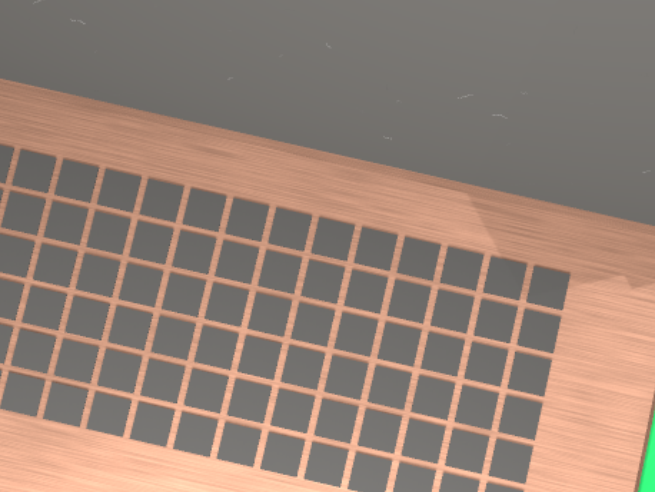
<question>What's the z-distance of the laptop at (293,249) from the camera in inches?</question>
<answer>32 inches.</answer>
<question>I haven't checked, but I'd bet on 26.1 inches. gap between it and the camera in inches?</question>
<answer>32 inches.</answer>
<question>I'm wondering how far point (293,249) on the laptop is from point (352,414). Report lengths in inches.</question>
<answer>3 inches.</answer>
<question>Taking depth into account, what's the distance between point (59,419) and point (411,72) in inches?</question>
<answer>8.4 inches.</answer>
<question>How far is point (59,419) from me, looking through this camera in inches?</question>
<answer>31.6 inches.</answer>
